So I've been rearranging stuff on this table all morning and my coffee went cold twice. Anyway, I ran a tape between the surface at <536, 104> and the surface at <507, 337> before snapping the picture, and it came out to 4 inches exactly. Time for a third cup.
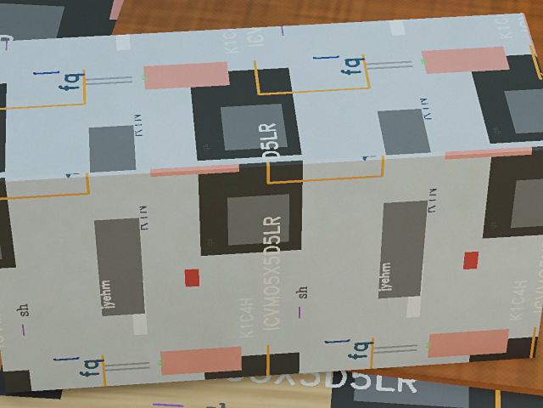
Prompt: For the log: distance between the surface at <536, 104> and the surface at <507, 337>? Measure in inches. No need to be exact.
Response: You said it's 4 inches.

